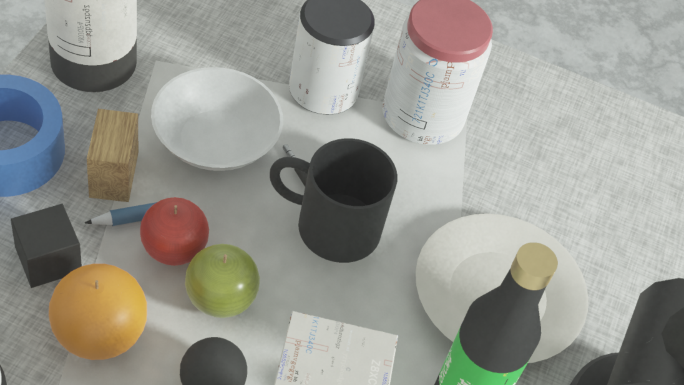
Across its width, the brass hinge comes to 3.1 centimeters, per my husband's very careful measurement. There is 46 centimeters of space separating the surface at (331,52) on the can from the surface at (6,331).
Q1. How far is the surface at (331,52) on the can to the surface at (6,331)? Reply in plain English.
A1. In the real scene, the surface at (331,52) on the can and the surface at (6,331) are separated by 46 centimeters, point to point.

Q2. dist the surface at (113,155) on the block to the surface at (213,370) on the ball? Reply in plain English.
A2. A straight line from the surface at (113,155) on the block to the surface at (213,370) on the ball would be 27 centimeters long.

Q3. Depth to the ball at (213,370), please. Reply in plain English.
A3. The depth of the ball at (213,370) is 105.3 centimeters.

